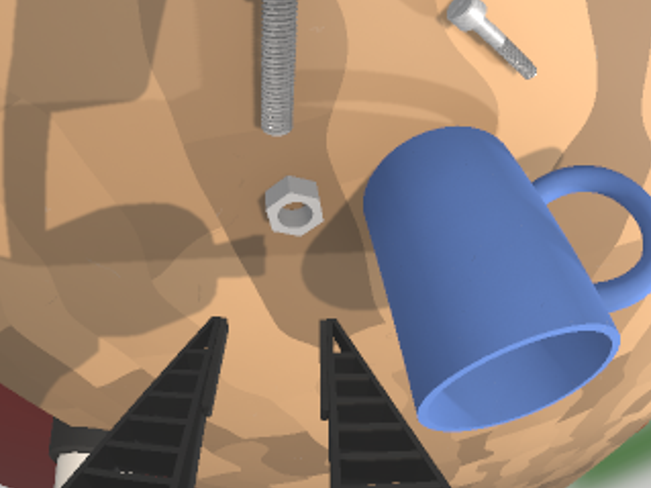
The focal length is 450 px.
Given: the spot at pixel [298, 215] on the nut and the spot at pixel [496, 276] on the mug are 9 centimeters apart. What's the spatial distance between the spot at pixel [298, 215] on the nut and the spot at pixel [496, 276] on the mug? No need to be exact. 9 centimeters
